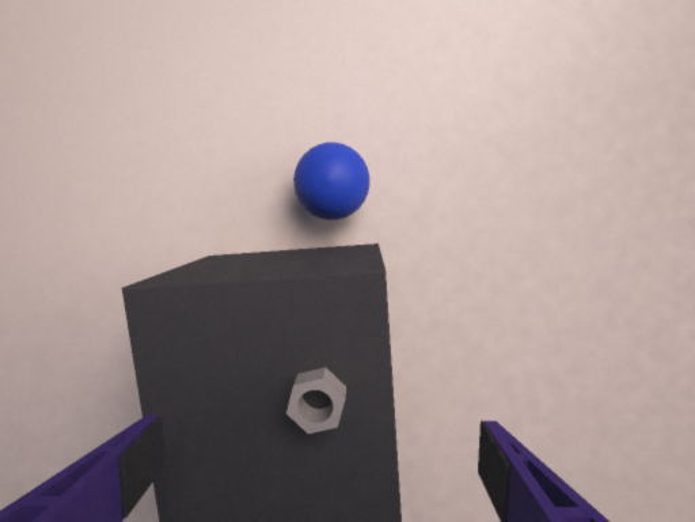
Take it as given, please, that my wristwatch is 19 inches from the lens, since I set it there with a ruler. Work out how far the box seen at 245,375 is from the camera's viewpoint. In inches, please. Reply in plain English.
Seen from the camera, the box seen at 245,375 lies at a depth of 6.3 inches.

